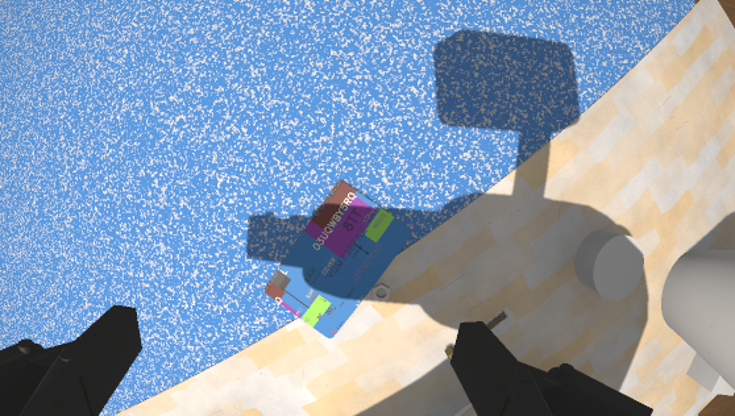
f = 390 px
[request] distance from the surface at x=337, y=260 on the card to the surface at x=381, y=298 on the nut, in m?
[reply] 0.035 m
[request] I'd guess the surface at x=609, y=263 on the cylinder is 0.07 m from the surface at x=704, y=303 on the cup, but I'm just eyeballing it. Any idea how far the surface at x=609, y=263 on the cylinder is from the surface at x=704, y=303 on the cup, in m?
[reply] 0.073 m
